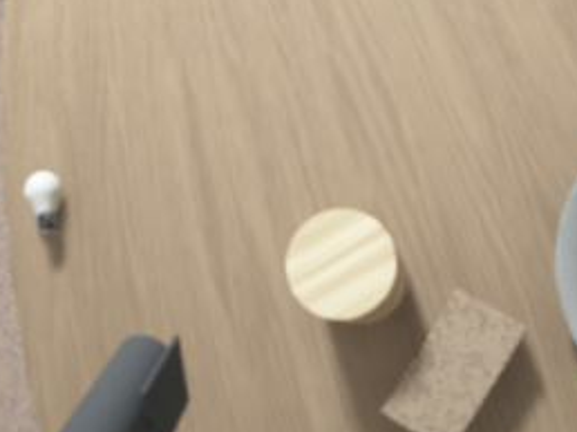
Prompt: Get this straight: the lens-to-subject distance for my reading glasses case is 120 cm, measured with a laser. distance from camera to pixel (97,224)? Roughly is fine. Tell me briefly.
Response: The z-distance from the camera to pixel (97,224) is 37 cm.

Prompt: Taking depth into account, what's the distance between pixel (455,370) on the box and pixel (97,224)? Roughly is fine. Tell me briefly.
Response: Straight-line distance, pixel (455,370) on the box to pixel (97,224): 24 cm.

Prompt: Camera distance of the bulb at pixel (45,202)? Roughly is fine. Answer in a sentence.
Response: The bulb at pixel (45,202) is at a depth of 37 cm.

